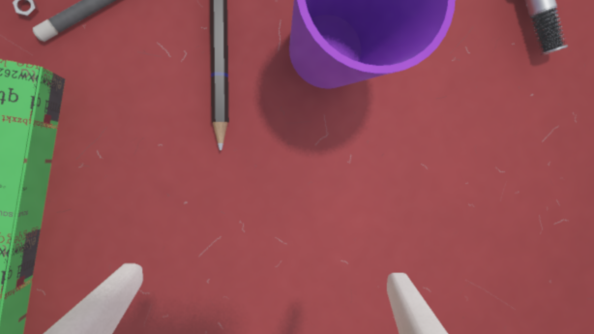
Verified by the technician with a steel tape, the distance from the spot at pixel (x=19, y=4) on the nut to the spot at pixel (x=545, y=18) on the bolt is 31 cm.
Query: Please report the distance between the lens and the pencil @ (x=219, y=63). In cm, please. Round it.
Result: 23
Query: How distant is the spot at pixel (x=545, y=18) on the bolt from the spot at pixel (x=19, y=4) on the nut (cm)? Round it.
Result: 31
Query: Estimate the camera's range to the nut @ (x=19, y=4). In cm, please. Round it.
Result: 22
